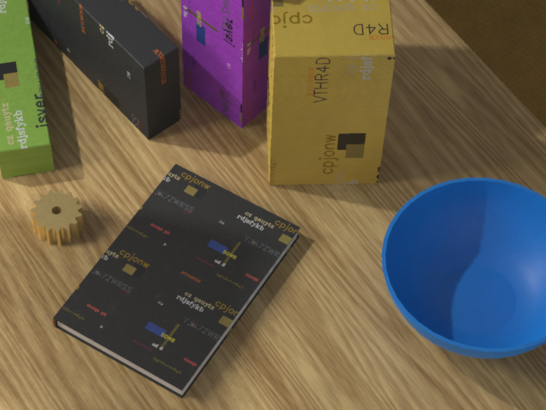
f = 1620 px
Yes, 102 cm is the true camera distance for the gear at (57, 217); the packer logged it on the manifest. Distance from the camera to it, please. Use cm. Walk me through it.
Depth ≈ 102.0 cm (as stated)
So the depth is 102.0 cm.
